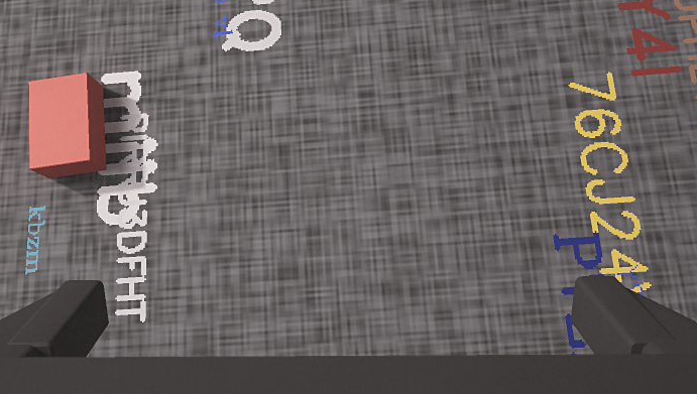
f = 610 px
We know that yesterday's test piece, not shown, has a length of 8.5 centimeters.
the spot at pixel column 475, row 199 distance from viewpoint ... 25 centimeters
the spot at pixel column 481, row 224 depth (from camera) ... 24.8 centimeters
